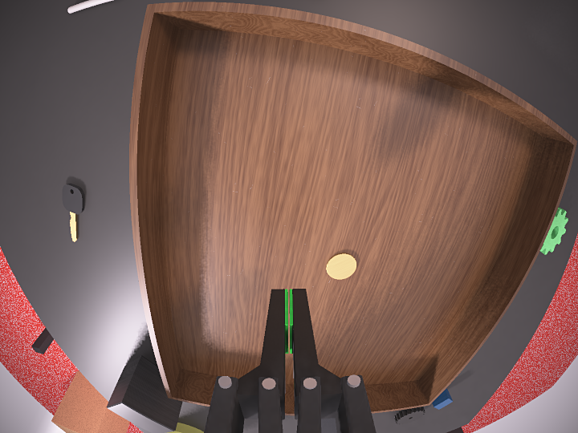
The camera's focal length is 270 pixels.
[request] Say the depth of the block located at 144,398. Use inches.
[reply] It's roughly 8 inches from the lens.
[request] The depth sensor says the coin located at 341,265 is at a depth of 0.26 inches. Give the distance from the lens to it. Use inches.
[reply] It looks closer to 7.4 inches, so I'd double-check that 0.26 inches.
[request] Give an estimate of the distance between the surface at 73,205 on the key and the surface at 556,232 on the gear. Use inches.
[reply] roughly 17.5 inches
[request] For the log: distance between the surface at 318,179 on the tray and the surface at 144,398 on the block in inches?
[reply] Estimated: 10.6 inches.
